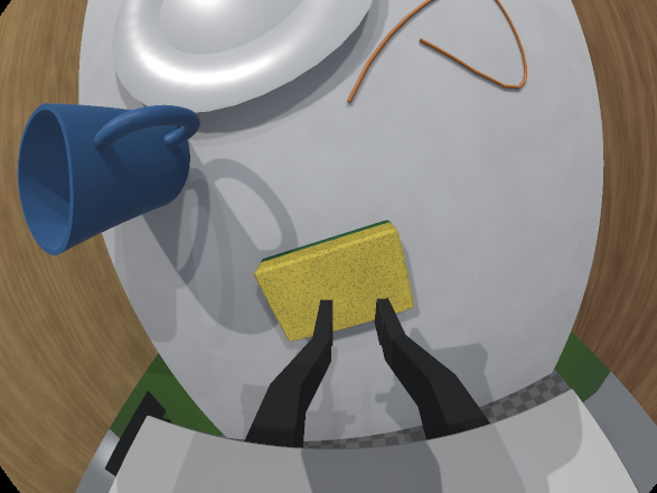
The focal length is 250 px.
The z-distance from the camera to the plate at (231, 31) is 12.4 cm.
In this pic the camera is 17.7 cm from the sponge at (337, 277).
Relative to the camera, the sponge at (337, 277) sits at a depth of 17.7 cm.
